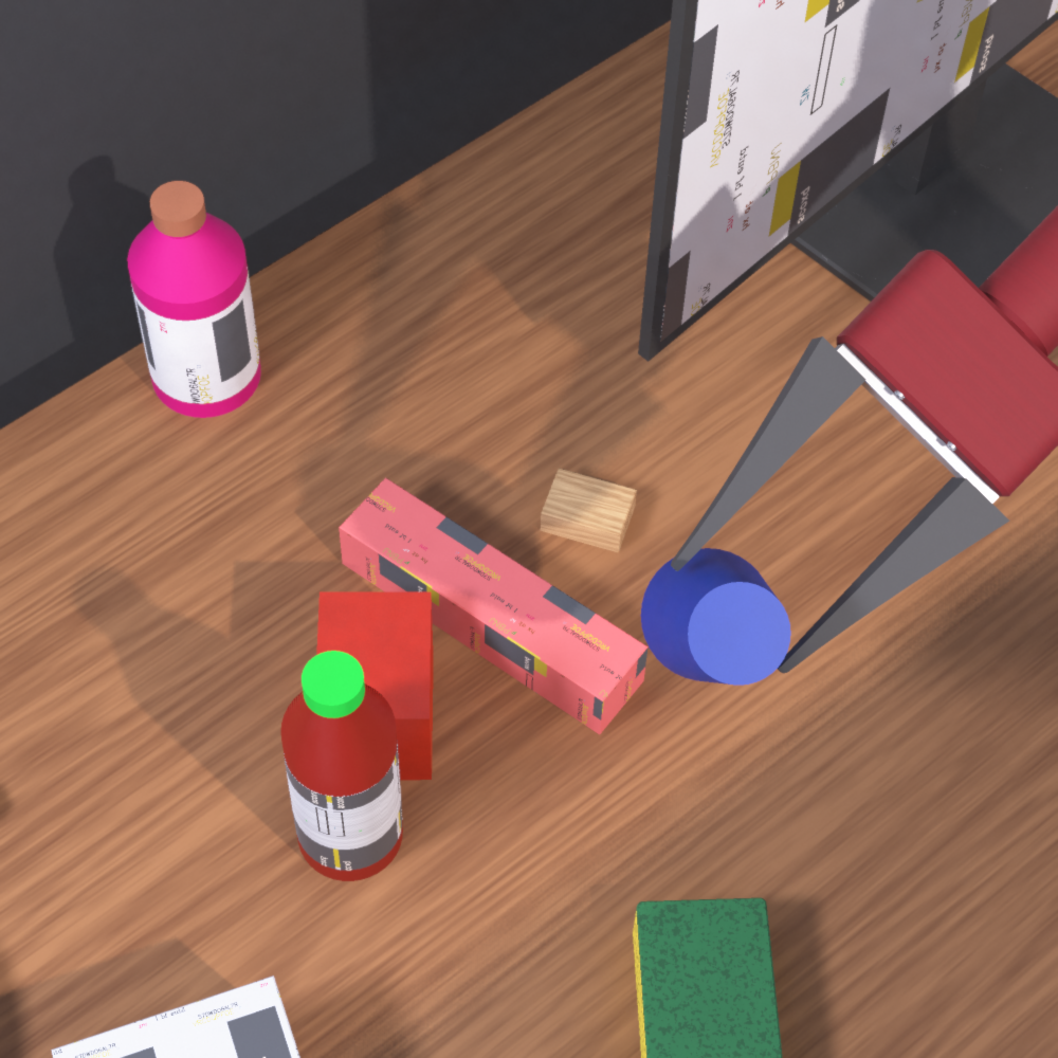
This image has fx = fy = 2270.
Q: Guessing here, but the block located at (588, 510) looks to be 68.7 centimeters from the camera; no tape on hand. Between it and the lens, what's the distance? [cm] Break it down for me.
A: Physical size: about 5.0 cm
Endpoints: (547, 498), (629, 521)
Size in pixels = sqrt((629 - 547)^2 + (521 - 498)^2) = 85 px
Distance = focal length * physical size / size in pixels = 2270 * 5.0 / 85 = 133.5 cm
